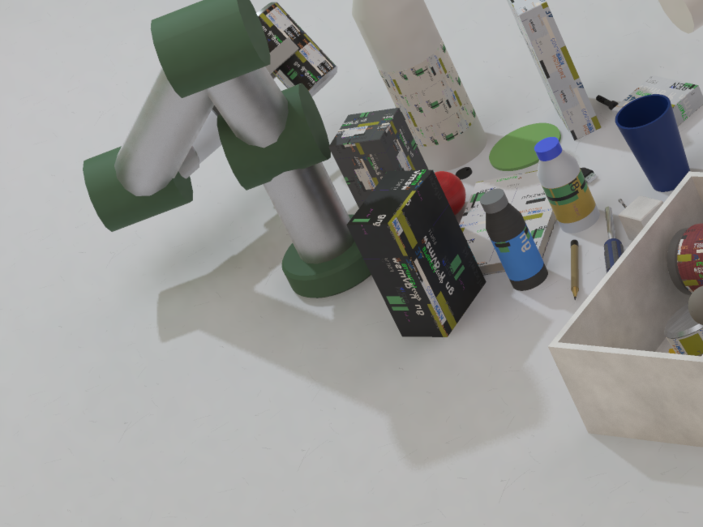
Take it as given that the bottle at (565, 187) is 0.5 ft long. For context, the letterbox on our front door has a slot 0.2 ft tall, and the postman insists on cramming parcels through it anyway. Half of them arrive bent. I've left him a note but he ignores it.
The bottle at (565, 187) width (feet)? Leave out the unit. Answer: 0.2
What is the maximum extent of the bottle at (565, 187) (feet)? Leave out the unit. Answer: 0.5
